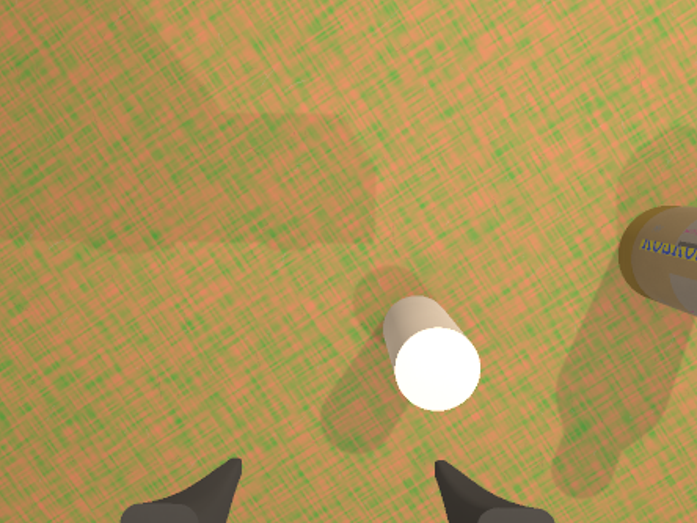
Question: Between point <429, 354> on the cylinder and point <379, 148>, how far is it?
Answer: About 0.128 metres.

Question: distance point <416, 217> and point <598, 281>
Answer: About 0.12 metres apart.

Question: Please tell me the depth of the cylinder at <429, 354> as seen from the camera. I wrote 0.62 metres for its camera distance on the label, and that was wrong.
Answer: Roughly 0.261 metres from the viewpoint.

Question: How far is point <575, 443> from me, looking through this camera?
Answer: Maybe 0.346 metres.

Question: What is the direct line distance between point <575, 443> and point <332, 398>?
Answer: Roughly 0.157 metres.

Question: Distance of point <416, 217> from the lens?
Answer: About 0.323 metres from the camera.

